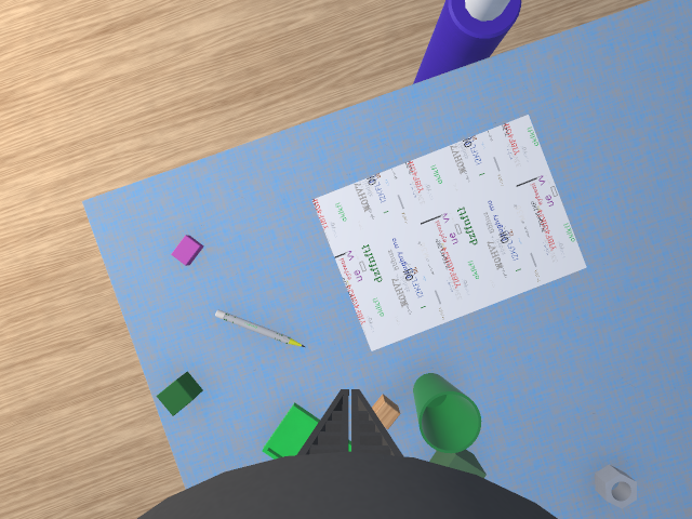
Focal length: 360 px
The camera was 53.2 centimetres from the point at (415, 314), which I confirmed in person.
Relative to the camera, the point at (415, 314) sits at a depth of 53.2 centimetres.
